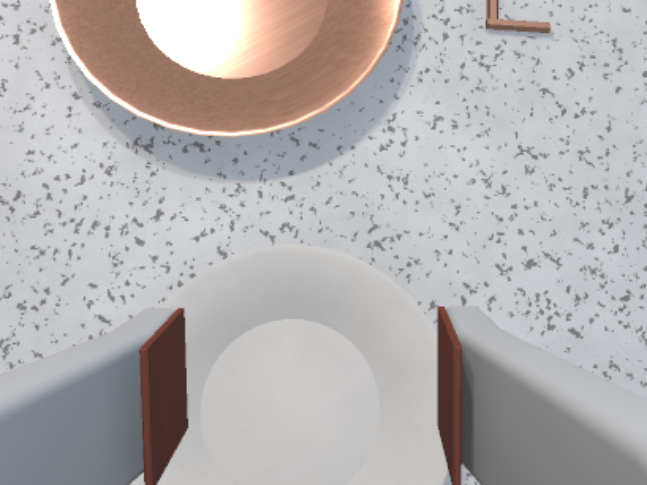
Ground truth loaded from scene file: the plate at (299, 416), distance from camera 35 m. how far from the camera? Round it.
I think there's been a mix-up: it looks like 35 cm, not 35 m.
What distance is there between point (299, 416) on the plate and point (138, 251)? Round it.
About 10 cm.
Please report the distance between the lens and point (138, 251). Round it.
About 36 cm.
